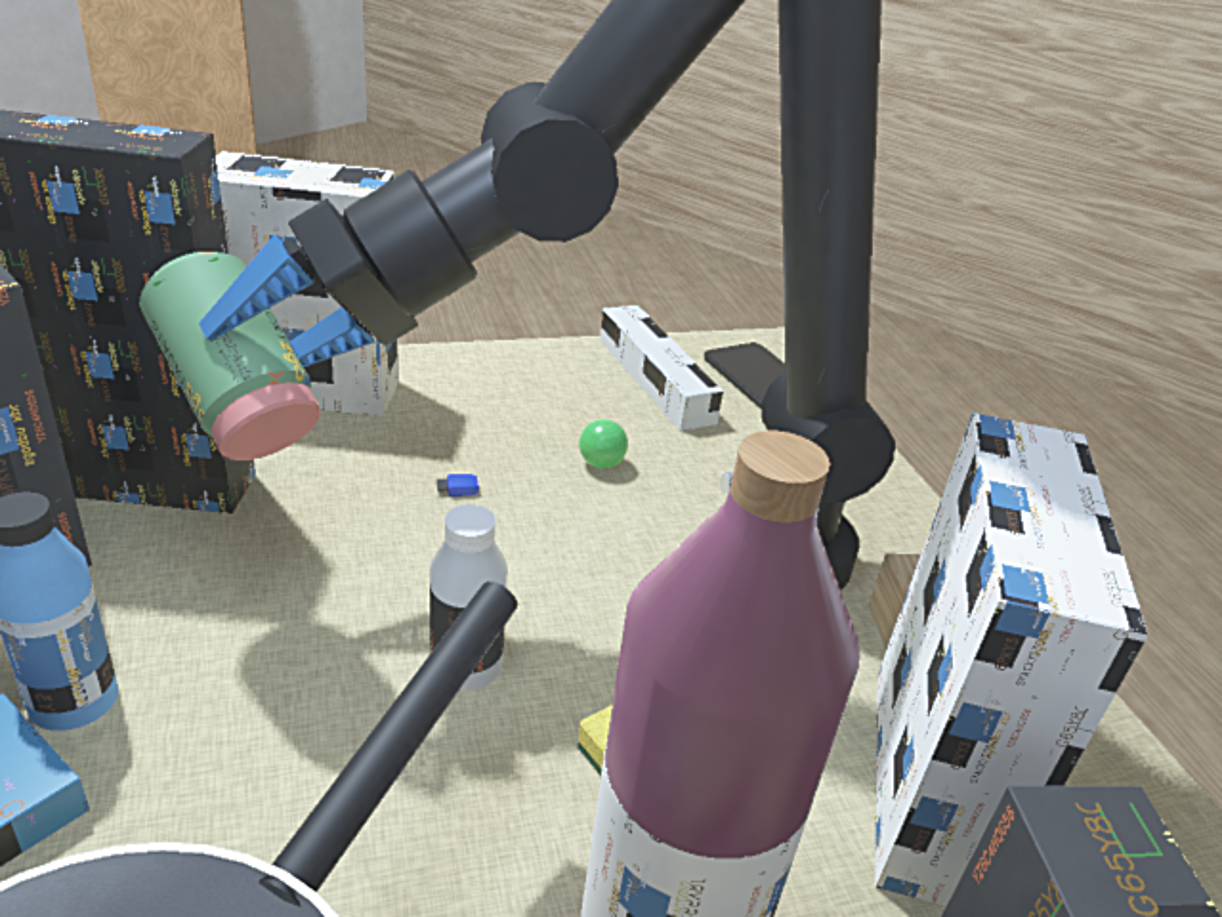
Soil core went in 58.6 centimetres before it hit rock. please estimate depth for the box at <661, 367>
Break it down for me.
Physical size: about 5.0 cm
Opposite edges: (642, 384), (679, 348)
Apparent size = sqrt((679 - 642)^2 + (384 - 348)^2) = 52 px
Focal length: about 990 px
Depth = focal length * physical size / apparent size = 990 * 5.0 / 52 = 95.2 cm
